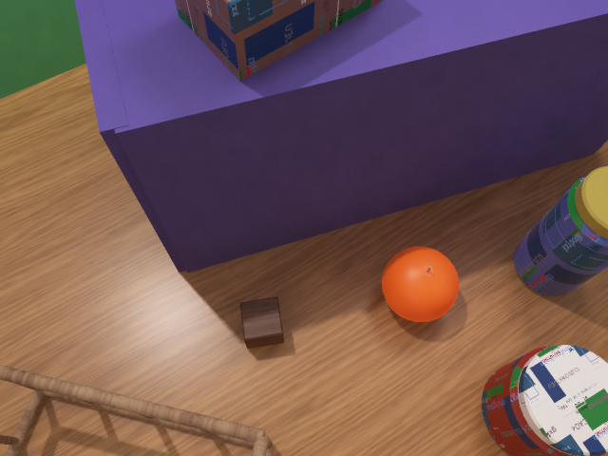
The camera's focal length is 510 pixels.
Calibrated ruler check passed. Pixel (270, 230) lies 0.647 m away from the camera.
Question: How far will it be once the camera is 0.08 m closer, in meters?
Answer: 0.567

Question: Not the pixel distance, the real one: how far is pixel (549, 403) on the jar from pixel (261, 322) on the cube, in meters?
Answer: 0.316

